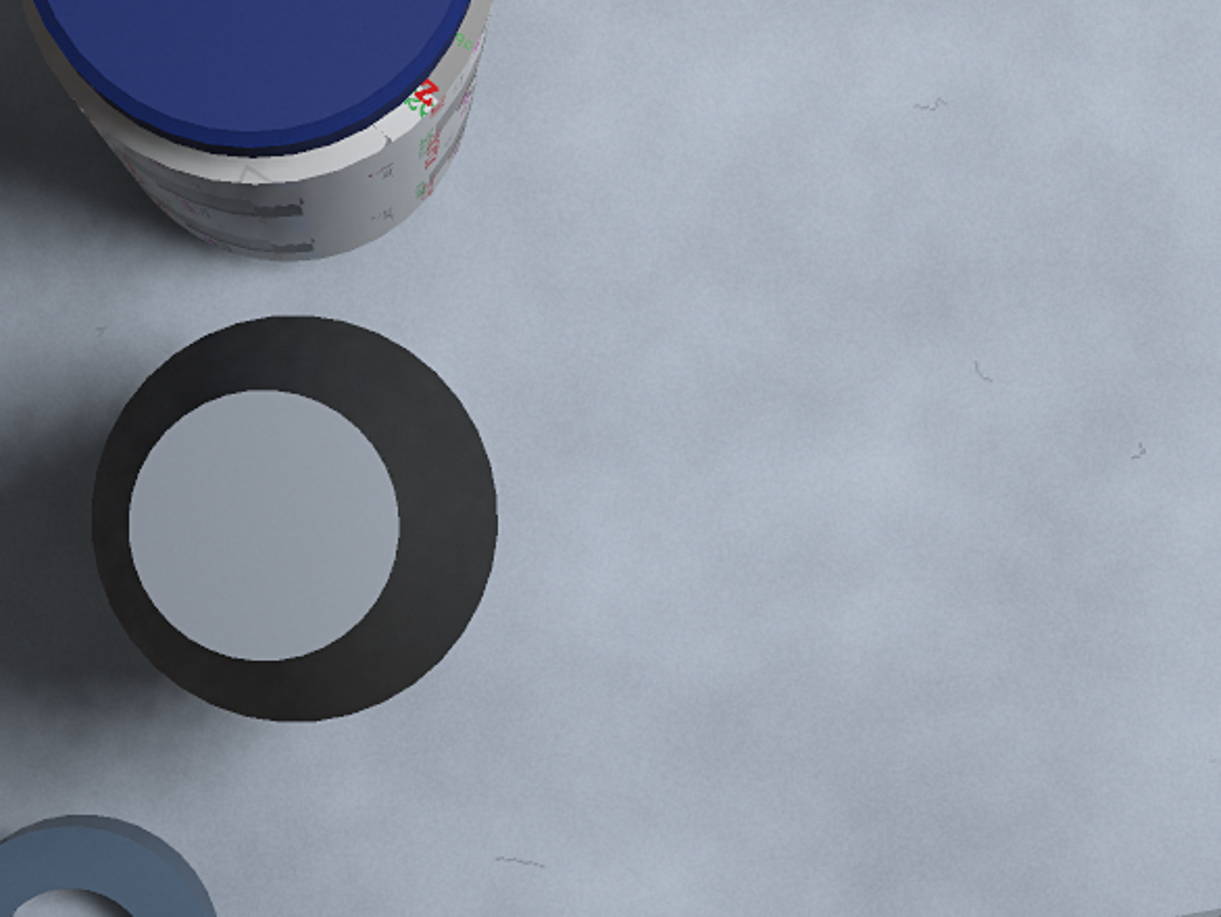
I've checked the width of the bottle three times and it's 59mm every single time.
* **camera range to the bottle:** 285mm
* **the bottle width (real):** 59mm
